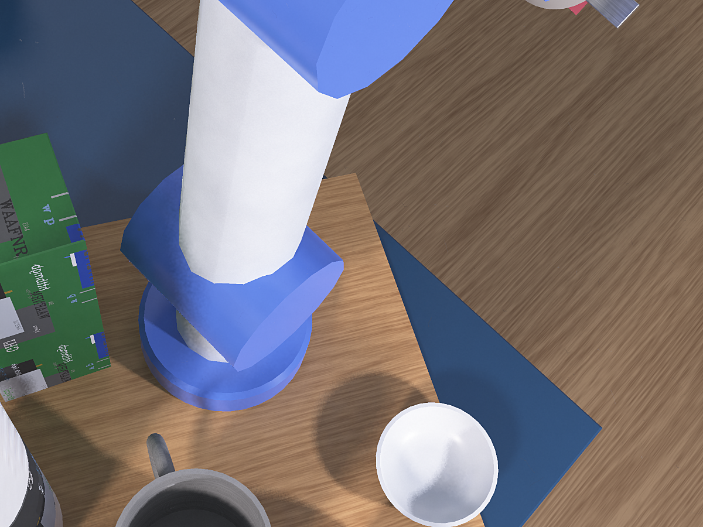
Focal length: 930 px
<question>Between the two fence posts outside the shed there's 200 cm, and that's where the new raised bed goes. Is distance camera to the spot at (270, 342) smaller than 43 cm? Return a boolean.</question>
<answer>false</answer>
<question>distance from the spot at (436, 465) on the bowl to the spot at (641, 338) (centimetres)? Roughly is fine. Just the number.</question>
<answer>98</answer>
